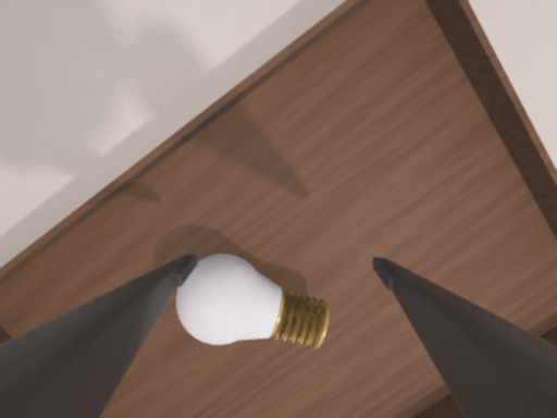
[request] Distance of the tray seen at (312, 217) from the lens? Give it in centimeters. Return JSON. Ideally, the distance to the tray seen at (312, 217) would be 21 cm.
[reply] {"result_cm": 18}
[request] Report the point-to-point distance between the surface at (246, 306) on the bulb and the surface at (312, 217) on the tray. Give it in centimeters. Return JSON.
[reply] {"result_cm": 6}
